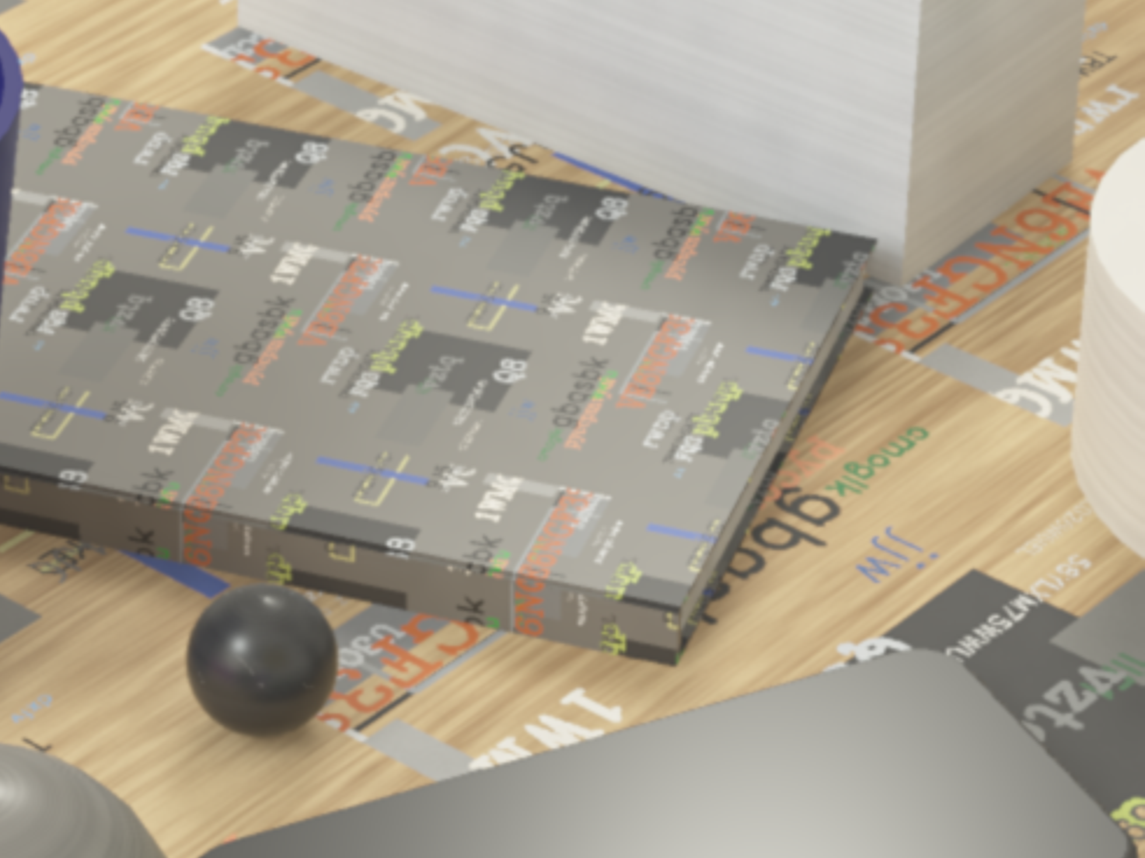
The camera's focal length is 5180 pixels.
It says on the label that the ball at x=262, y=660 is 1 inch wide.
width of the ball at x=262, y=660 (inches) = 1
